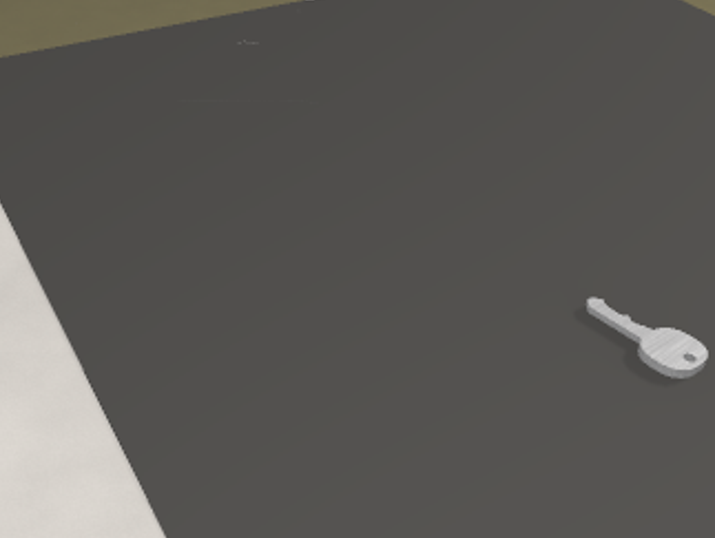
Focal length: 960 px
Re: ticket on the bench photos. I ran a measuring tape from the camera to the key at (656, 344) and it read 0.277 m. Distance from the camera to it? 0.277 m
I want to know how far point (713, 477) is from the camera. around 0.242 m
